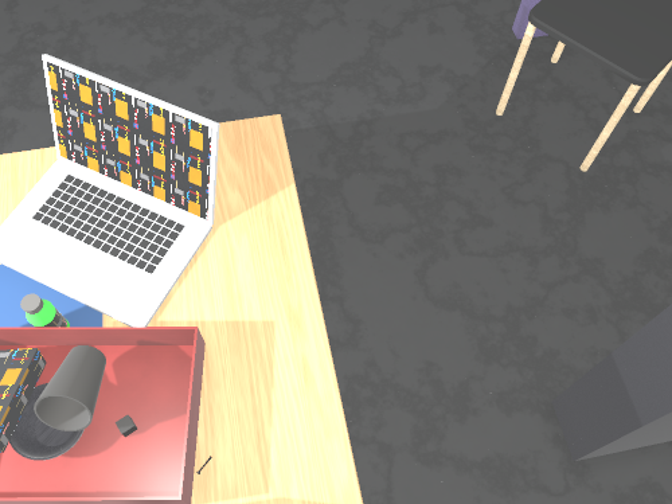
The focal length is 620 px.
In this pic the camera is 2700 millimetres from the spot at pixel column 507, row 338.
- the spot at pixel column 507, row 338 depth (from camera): 2700 millimetres
